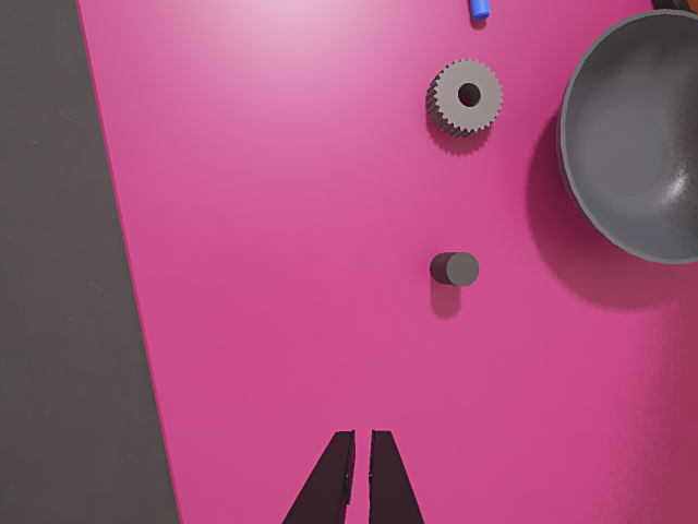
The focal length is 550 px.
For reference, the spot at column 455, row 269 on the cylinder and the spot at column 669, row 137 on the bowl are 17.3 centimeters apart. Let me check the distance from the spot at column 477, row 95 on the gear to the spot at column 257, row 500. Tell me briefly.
I get 25.2 centimeters.

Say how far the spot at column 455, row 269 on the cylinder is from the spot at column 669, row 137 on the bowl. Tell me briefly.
17.3 centimeters

